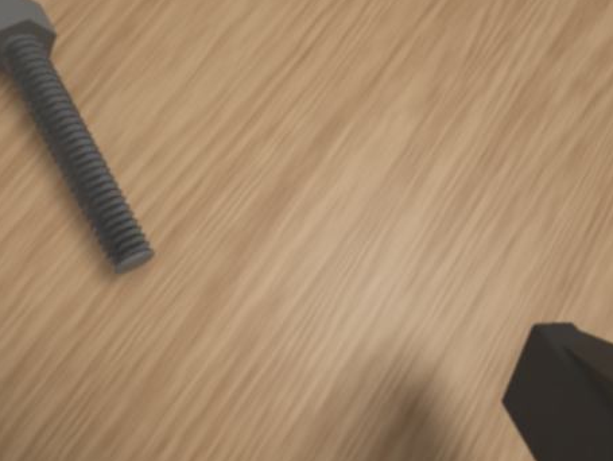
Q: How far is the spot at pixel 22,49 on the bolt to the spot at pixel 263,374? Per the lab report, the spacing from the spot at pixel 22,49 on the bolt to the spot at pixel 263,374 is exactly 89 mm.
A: 89 mm
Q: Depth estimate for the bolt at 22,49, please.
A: 104 mm
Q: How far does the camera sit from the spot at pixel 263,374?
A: 110 mm
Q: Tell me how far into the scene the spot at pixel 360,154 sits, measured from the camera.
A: 130 mm
